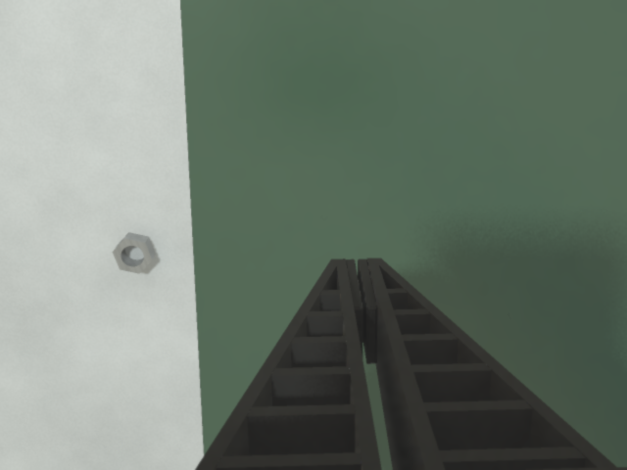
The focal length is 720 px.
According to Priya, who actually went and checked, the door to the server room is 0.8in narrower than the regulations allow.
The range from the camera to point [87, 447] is 11.9in.
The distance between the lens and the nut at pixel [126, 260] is 10.6in.
